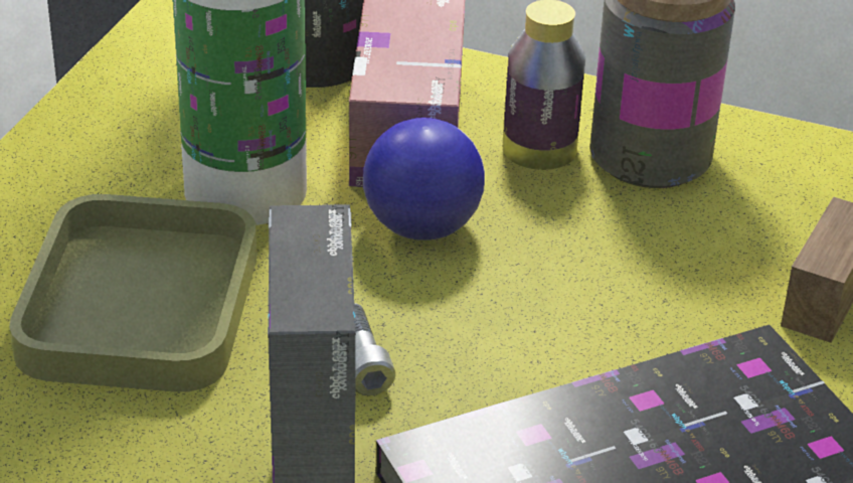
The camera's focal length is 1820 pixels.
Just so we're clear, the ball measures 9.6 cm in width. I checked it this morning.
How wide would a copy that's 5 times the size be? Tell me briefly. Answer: That comes to 48 cm.
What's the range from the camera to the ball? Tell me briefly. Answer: 142 cm from the camera.
